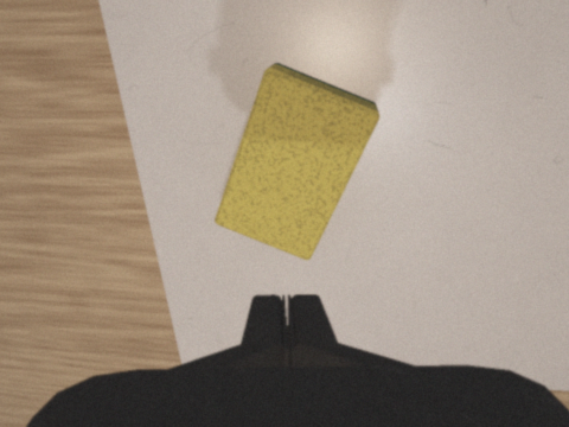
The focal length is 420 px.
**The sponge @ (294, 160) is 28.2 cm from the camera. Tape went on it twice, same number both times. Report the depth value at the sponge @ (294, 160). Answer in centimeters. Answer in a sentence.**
The distance between the lens and the sponge @ (294, 160) is 28.2 cm.

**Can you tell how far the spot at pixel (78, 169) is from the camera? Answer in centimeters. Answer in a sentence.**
The depth at the spot at pixel (78, 169) is 34.8 cm.

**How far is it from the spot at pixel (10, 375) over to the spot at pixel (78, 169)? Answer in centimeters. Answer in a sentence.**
The Euclidean distance from the spot at pixel (10, 375) to the spot at pixel (78, 169) measures 30.1 cm.

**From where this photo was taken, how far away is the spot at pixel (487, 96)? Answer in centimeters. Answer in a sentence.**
The depth of the spot at pixel (487, 96) is 28.2 cm.

